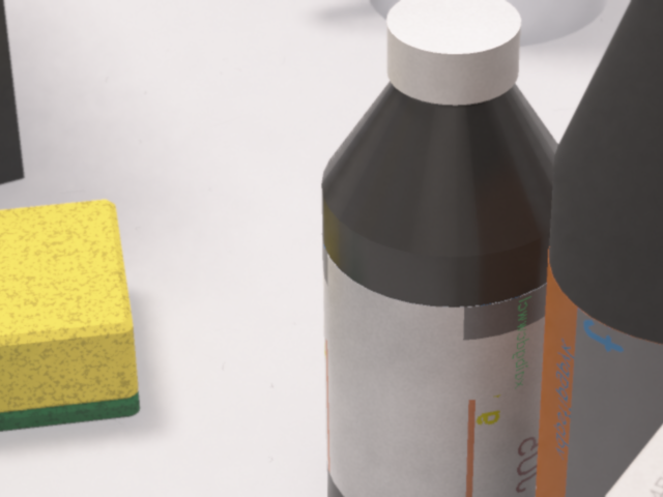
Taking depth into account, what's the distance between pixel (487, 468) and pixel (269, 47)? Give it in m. It comes to 0.277 m.
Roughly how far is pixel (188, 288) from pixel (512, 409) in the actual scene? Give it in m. Around 0.158 m.
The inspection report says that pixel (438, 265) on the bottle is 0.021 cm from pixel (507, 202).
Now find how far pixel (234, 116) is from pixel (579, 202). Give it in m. About 0.308 m, straight-line.
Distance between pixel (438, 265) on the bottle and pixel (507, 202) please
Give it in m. Roughly 0.021 m. The 0.021 cm figure must have the wrong number or unit.
